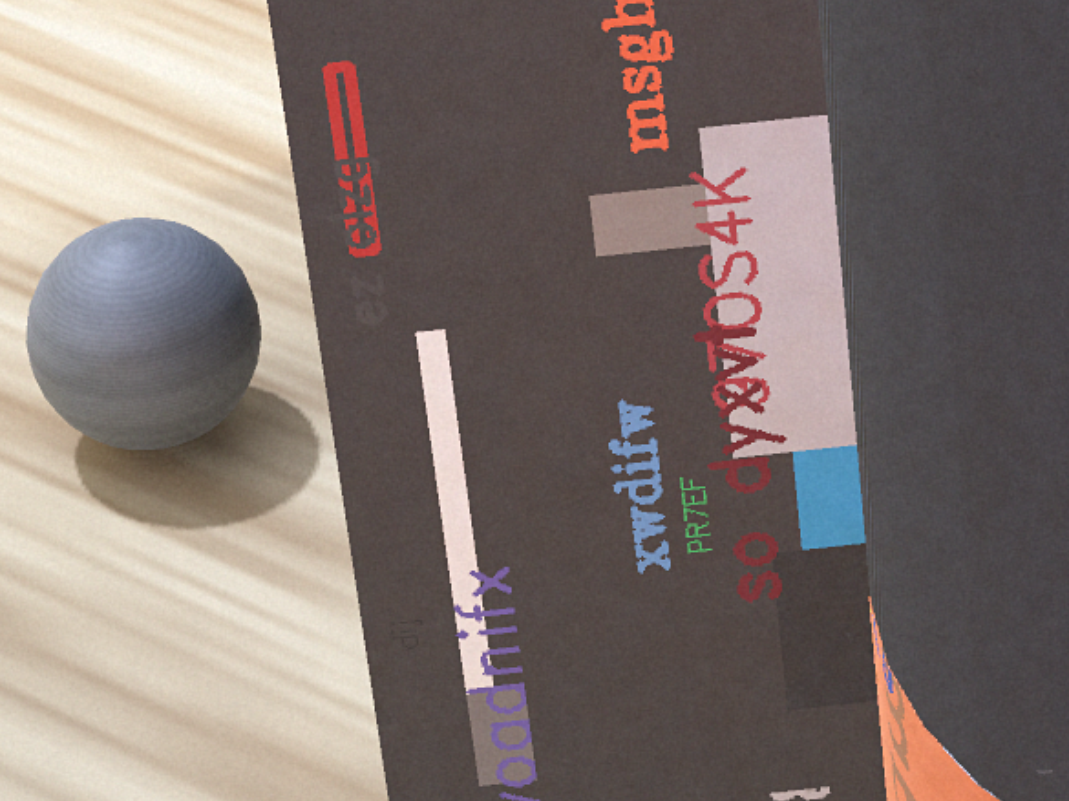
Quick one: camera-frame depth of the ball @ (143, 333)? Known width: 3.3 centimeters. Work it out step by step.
True size: about 3.3 cm (from the question)
Opposite edges: (26, 333), (260, 333)
Apparent size = 260 - 26 = 234 px
Focal length: about 6020 px
Depth = focal length * true size / apparent size = 6020 * 3.3 / 234 = 84.9 cm
